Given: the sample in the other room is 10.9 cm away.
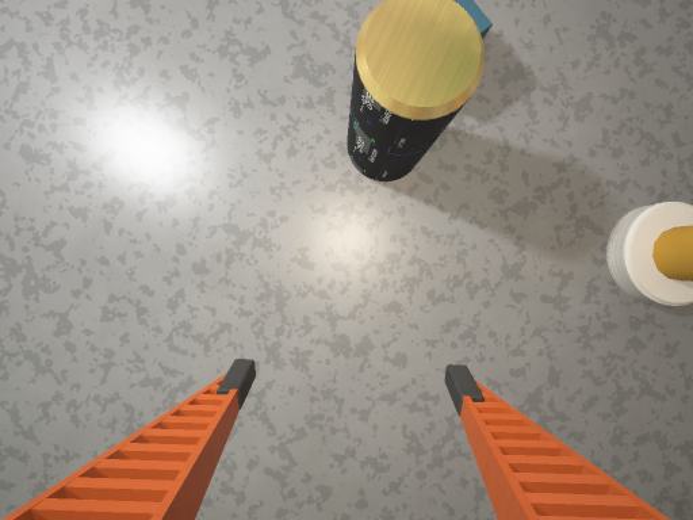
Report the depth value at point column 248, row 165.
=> 26.7 cm.
